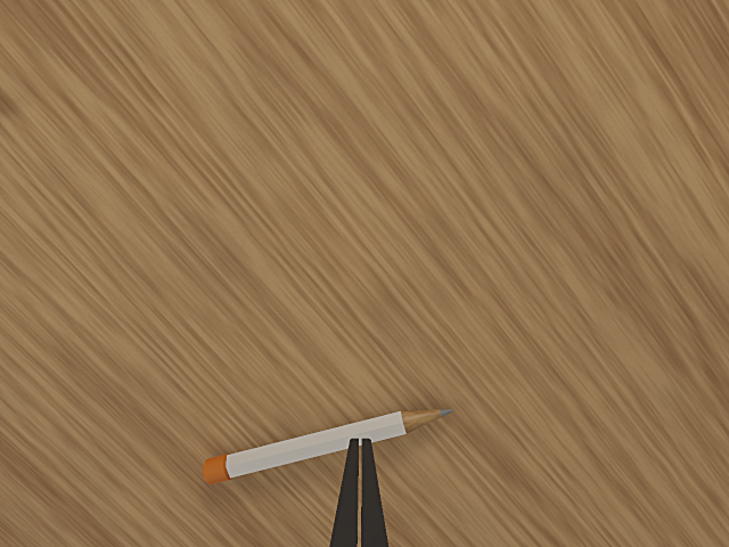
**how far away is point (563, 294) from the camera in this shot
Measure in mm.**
193 mm

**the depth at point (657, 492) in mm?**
212 mm

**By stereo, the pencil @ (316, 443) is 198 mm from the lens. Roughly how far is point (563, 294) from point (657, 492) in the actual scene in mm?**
91 mm

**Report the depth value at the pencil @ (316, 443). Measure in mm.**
198 mm

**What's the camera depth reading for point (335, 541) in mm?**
119 mm

